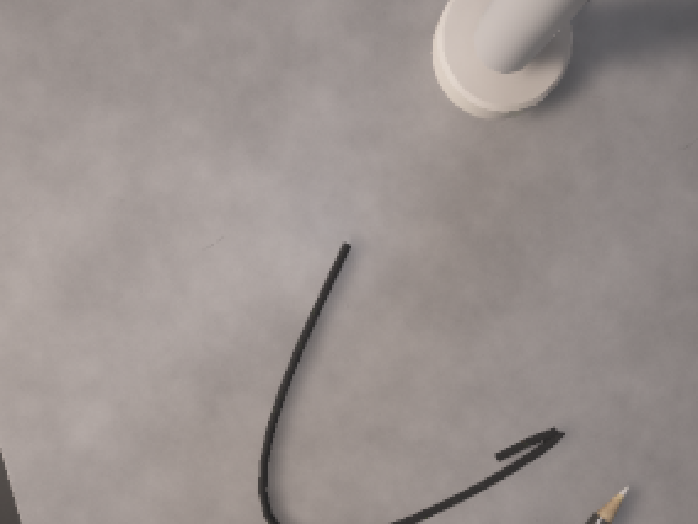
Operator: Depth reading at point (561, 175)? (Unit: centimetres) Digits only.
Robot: 40.8
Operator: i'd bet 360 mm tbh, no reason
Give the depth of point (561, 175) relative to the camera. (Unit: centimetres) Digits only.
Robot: 40.8
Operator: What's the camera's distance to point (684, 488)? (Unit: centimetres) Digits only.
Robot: 40.1
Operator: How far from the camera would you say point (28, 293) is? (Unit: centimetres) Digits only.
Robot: 37.9
